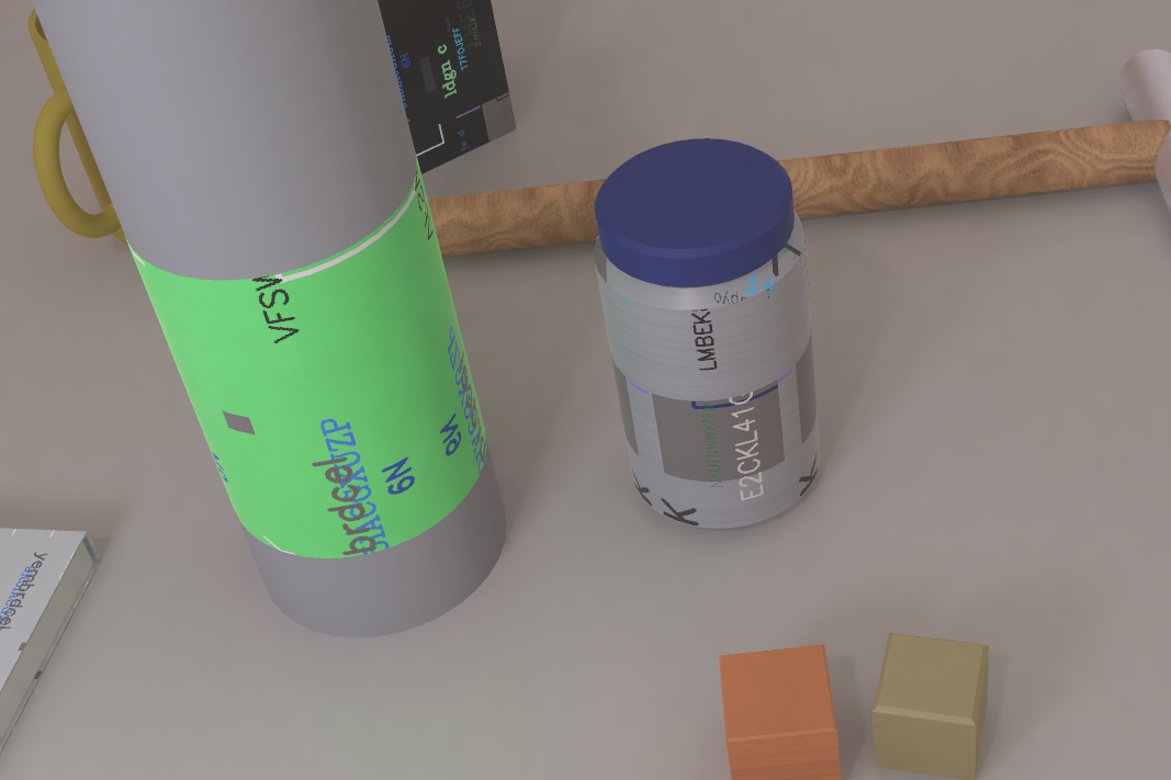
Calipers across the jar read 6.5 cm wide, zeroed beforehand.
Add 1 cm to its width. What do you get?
7.5 cm
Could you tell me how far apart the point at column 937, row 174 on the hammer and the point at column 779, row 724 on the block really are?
approx. 28.8 cm
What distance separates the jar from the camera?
approx. 53.6 cm
